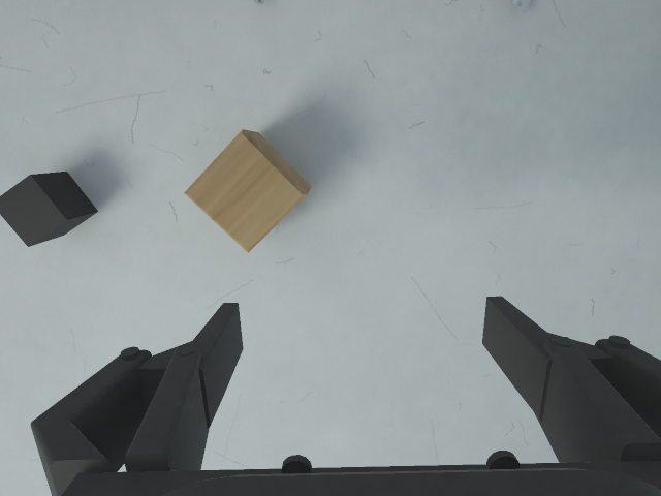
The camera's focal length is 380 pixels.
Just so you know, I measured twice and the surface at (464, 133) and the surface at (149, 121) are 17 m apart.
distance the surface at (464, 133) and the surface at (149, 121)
That 17 m doesn't fit this picture. I'd estimate 17.2 cm.
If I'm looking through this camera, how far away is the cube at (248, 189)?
Around 17.5 cm.
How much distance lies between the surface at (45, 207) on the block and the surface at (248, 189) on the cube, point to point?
Around 10.8 cm.
